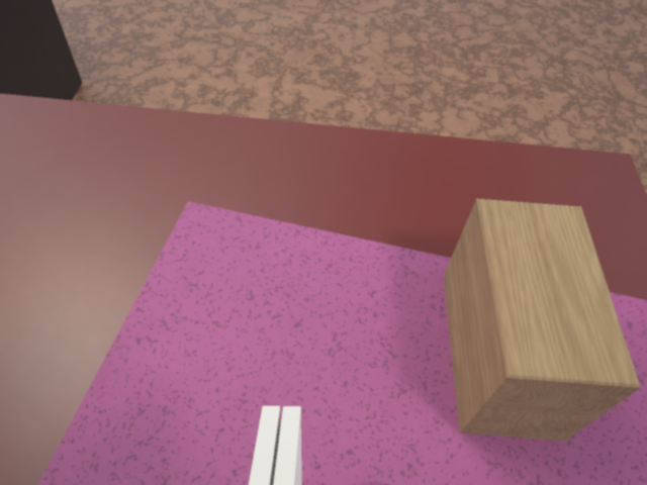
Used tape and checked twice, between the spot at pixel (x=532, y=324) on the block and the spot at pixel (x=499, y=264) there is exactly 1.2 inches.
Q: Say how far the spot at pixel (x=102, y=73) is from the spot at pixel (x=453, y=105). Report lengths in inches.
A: 51.2 inches
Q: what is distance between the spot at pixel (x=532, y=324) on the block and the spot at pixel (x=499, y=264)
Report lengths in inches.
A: 1.2 inches
